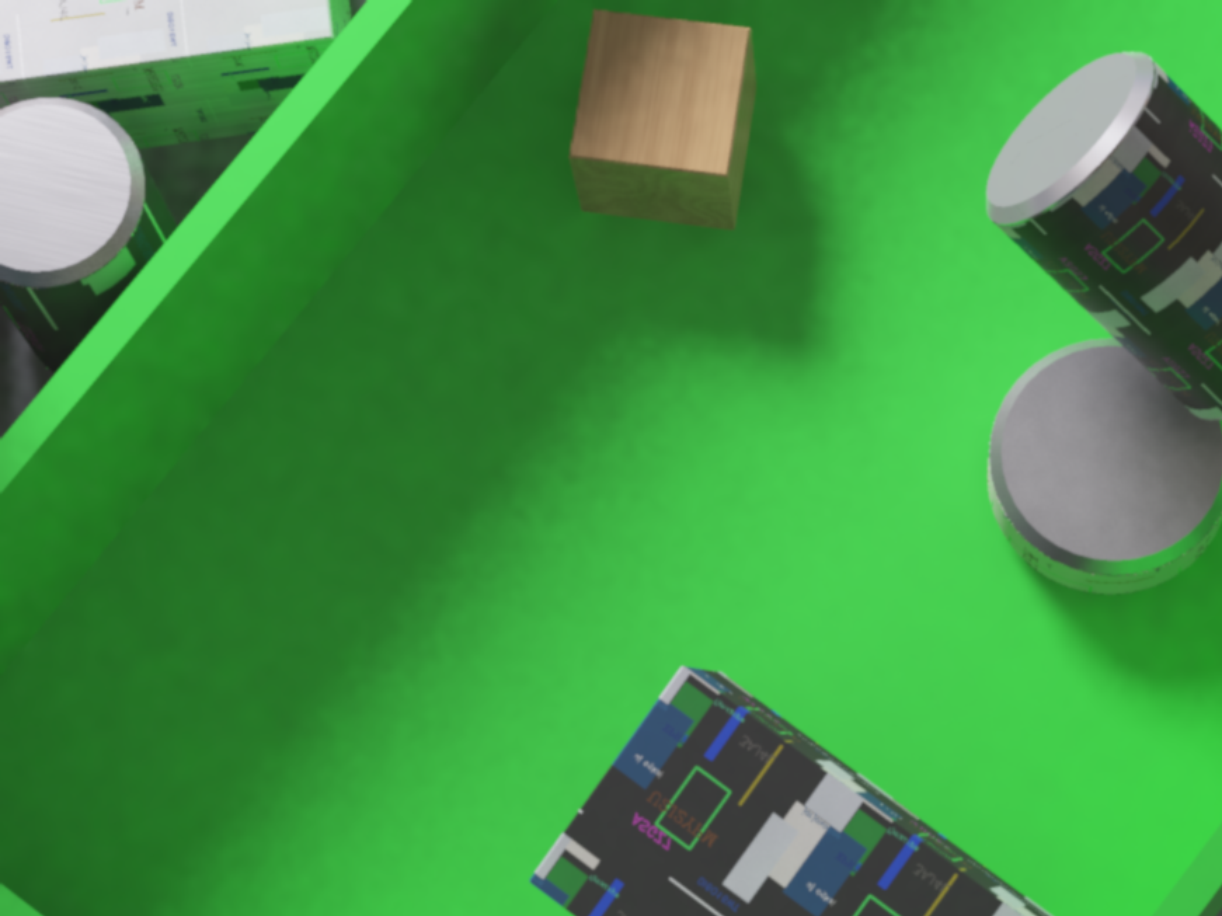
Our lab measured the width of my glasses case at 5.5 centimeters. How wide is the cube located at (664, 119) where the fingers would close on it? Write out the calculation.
Depth ≈ 134.4 cm
Edge pixels: (577, 108), (748, 130)
Size in the image = sqrt((748 - 577)^2 + (130 - 108)^2) = 172 px
Focal length ≈ 3870 px
Actual size = depth * size in the image / focal length = 134.4 * 172 / 3870 = 6.0 cm
